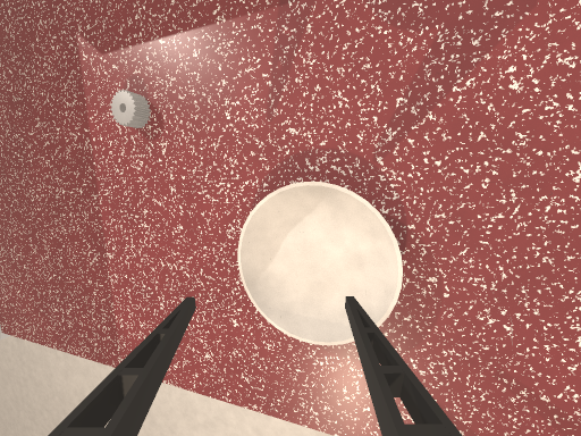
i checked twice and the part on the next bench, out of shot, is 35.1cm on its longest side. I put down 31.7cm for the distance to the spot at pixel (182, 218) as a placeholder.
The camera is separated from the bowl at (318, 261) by 23.7cm.
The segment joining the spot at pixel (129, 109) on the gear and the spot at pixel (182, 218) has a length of 12.2cm.
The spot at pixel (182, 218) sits 28.8cm from the camera.
